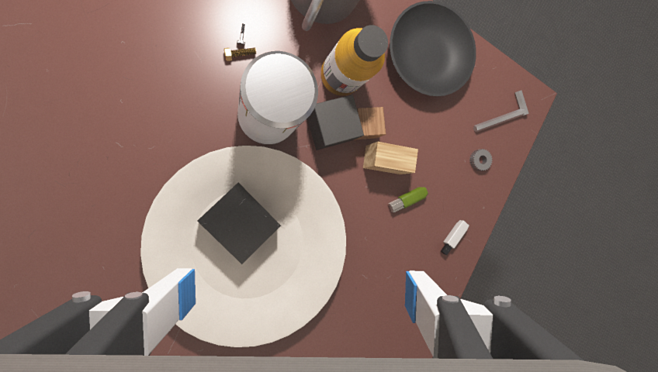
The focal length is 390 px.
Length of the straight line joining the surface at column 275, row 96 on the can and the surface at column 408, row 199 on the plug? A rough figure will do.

That's roughly 9 in.

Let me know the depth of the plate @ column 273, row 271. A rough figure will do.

The camera is 17 in from the plate @ column 273, row 271.

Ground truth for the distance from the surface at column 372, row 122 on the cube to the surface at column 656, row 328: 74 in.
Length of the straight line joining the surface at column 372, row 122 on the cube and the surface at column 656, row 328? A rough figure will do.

You said it's 74 in.

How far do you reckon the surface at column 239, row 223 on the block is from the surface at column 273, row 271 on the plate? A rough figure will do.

Straight line: 3 in.

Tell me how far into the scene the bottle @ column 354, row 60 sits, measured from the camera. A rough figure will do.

The depth is 15 in.

